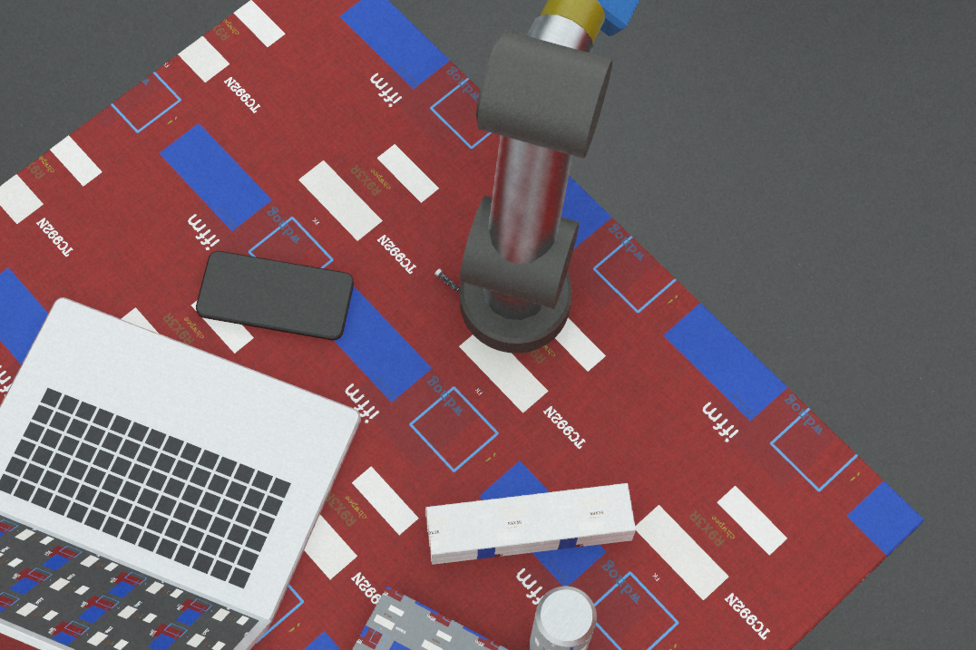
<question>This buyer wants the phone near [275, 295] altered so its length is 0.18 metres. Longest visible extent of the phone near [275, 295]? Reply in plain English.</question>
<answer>0.15 metres, roughly.</answer>
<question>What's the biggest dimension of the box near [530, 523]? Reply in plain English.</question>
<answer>Probably 0.19 metres.</answer>
